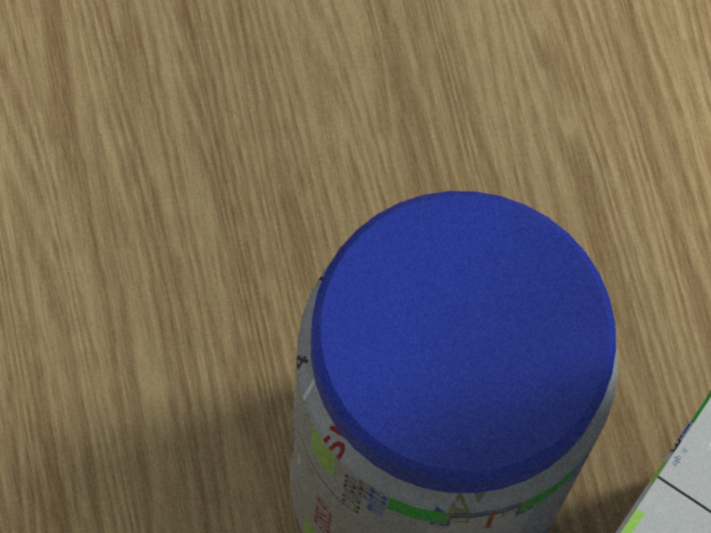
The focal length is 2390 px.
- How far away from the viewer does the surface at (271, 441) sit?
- 67.9 cm
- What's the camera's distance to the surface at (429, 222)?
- 54.9 cm
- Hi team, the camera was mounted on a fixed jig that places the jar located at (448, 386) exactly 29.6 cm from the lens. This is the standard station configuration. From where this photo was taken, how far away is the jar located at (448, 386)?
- 29.6 cm
